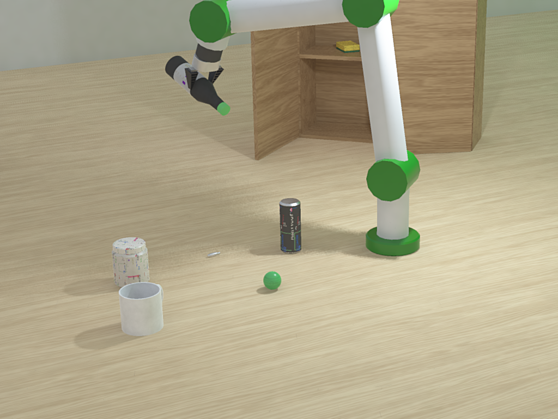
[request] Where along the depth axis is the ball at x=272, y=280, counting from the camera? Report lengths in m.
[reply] 2.4 metres
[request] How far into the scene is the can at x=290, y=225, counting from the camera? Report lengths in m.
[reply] 2.6 metres
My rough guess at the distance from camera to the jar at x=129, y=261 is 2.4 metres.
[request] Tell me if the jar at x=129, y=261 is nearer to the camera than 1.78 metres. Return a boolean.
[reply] false
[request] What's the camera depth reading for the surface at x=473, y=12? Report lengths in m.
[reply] 3.26 metres
